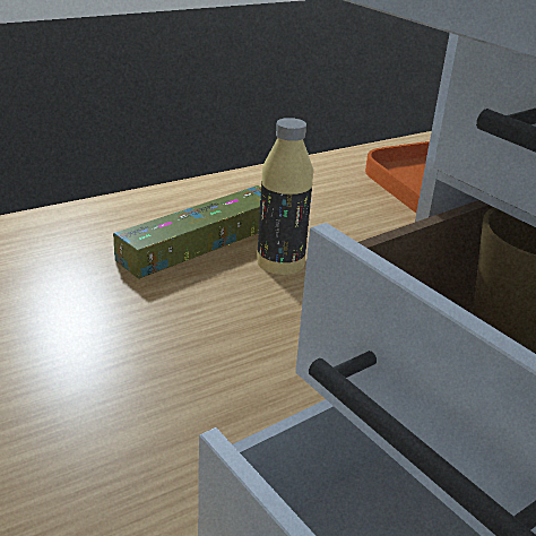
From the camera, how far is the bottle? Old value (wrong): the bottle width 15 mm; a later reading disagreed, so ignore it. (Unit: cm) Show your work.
Real span ≈ 5.2 cm
Opposite edges: (260, 194), (310, 197)
Span in the image = √((310 − 260)² + (197 − 194)²) = 50 px
Focal length ≈ 730 px
Depth = focal length × real span ÷ span in the image = 730 × 5.2 ÷ 50 = 75.9 cm
